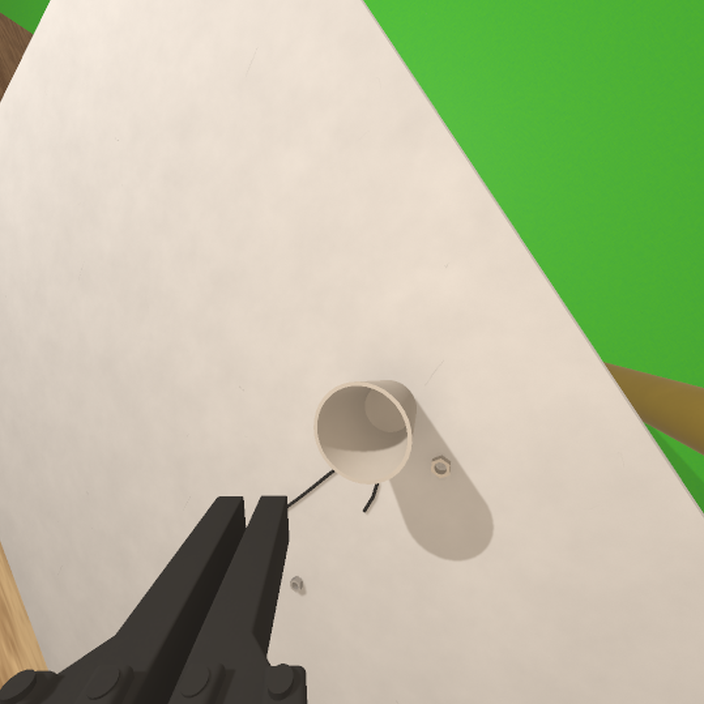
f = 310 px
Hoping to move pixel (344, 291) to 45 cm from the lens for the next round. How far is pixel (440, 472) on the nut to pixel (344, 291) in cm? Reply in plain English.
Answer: A straight line from pixel (440, 472) on the nut to pixel (344, 291) would be 19.1cm long.
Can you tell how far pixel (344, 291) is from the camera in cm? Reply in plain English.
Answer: The scene depth at pixel (344, 291) is 30.8cm.
